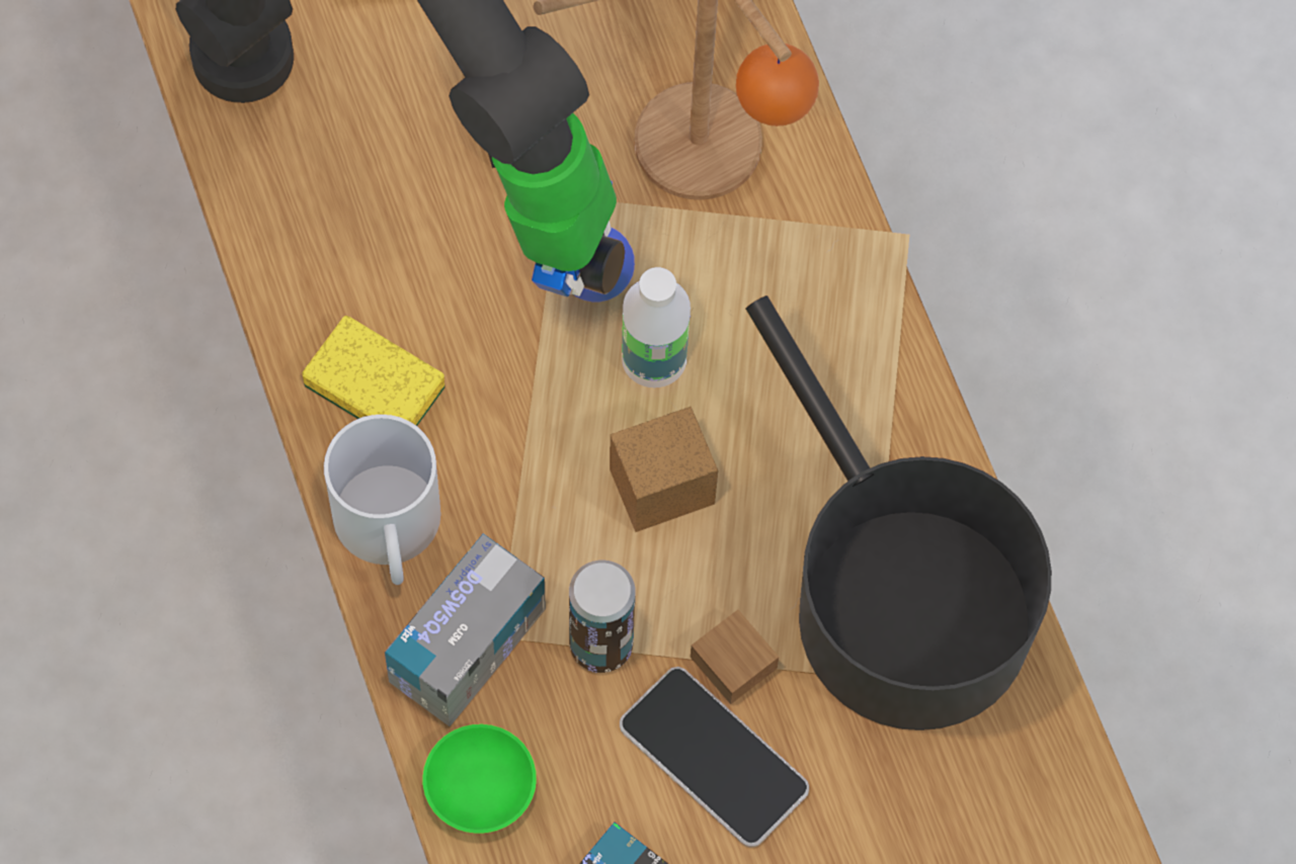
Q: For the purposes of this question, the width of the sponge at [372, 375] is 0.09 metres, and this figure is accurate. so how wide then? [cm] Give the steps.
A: Physical size = 9.0 cm, as given
So the width is 9.0 cm.
